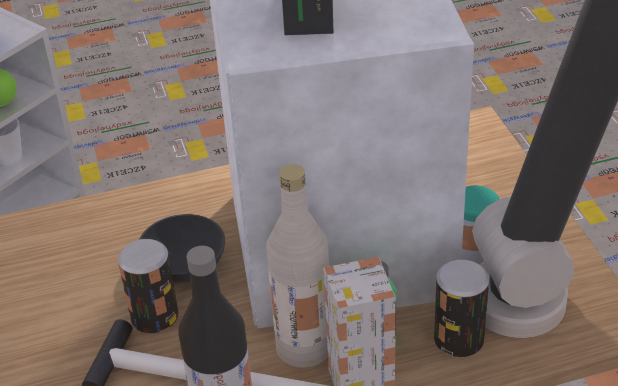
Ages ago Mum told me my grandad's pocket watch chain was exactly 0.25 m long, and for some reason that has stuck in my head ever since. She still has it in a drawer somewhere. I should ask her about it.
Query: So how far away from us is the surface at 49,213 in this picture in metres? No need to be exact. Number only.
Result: 1.7
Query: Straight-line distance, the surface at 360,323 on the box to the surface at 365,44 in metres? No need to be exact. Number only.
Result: 0.3
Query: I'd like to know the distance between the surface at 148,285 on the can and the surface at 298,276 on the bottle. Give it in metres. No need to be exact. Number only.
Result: 0.2
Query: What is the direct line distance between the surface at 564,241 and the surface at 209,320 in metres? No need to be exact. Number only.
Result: 0.6
